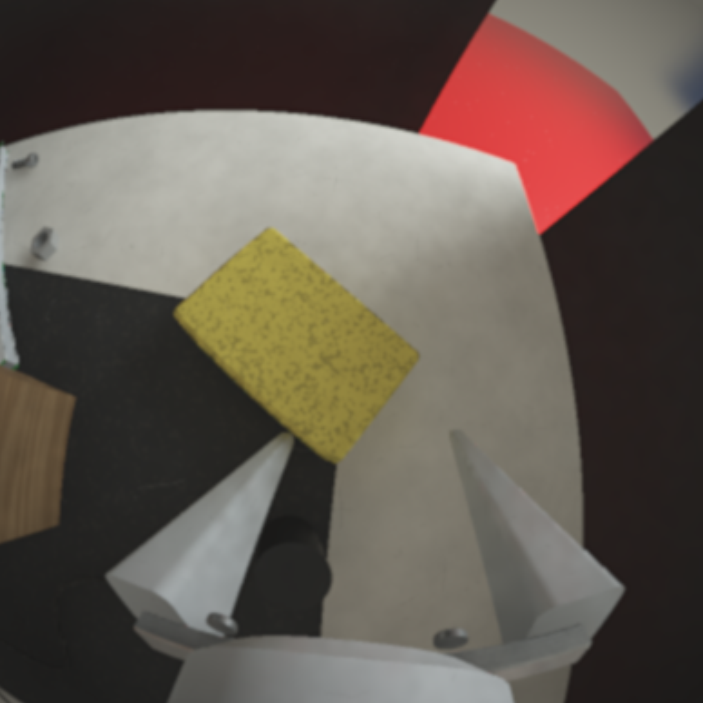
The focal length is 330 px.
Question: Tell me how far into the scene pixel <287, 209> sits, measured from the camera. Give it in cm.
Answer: 19.5 cm

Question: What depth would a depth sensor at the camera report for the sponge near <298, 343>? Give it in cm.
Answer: 13.4 cm

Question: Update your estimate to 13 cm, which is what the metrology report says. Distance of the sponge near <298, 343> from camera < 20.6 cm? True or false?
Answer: True

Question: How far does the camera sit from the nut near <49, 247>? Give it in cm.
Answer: 14.3 cm

